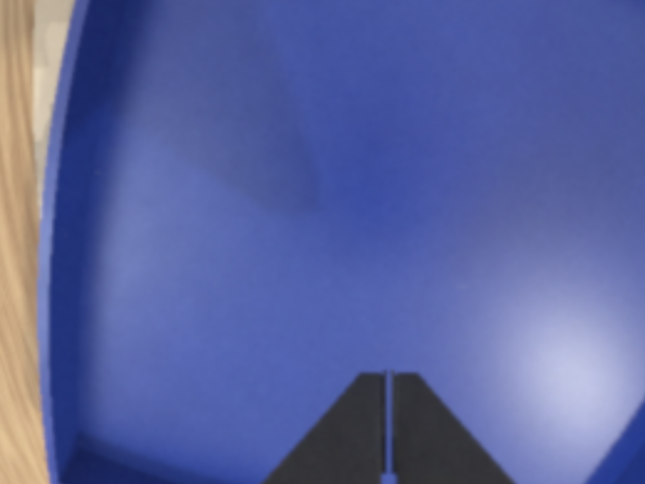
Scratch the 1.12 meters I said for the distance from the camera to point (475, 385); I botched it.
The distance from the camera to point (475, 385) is 0.185 meters.
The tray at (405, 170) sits 0.157 meters from the camera.
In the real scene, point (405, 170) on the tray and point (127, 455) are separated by 0.176 meters, point to point.
